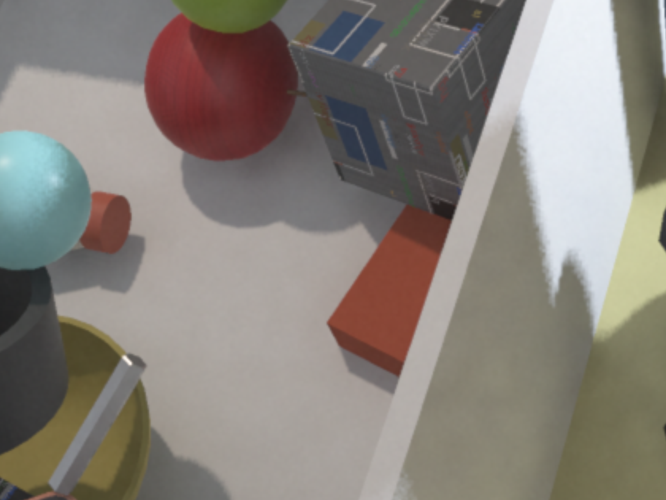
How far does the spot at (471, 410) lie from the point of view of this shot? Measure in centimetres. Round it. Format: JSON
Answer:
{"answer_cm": 49}
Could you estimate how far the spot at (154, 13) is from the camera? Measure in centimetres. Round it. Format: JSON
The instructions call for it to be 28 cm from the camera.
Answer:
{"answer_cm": 83}
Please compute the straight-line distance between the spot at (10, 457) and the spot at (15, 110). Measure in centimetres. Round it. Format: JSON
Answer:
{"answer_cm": 21}
